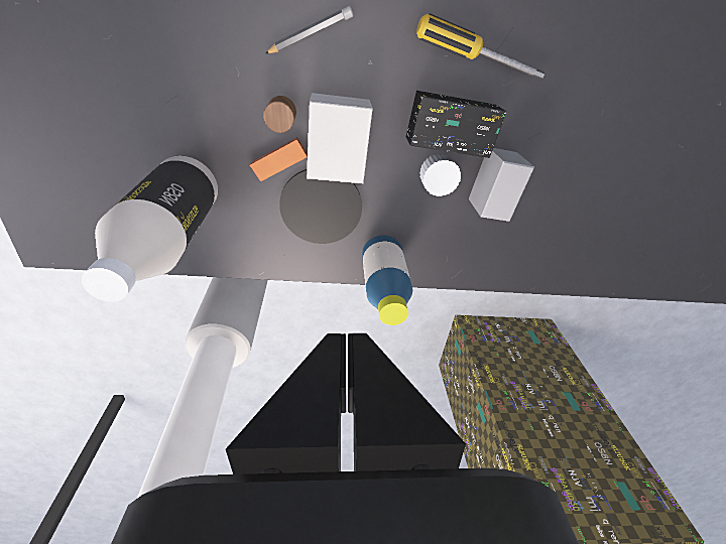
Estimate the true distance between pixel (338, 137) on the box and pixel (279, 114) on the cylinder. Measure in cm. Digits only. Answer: 5.9
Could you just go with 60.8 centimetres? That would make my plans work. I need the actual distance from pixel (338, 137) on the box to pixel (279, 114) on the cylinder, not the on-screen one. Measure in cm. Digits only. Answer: 5.9
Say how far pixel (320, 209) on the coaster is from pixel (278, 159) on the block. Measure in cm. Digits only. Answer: 7.2
